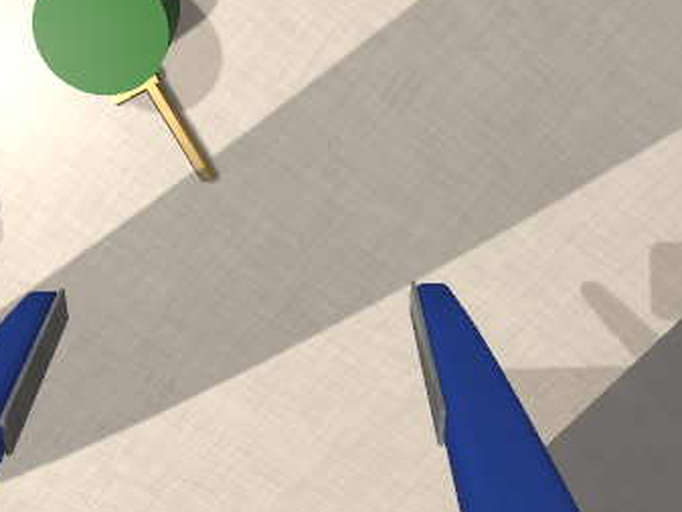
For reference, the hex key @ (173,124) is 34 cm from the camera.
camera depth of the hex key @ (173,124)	34 cm
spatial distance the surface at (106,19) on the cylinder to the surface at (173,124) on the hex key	6 cm
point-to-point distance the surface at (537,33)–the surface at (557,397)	17.1 cm
